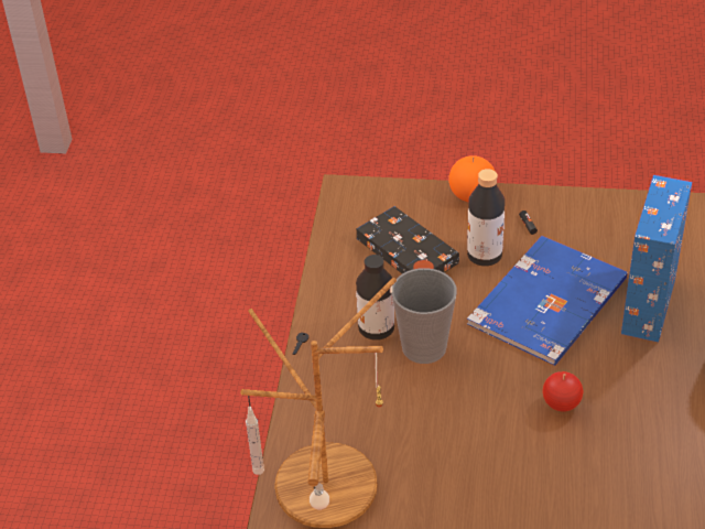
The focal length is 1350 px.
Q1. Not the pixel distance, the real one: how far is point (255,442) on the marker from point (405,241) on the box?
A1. Looks like 0.58 meters.

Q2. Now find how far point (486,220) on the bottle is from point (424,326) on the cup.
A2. Just about 0.41 meters.

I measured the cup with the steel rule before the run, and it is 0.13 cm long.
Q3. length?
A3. That 0.13 cm doesn't fit this picture. I'd estimate 0.13 meters.

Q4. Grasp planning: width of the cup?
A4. Probably around 0.08 meters.

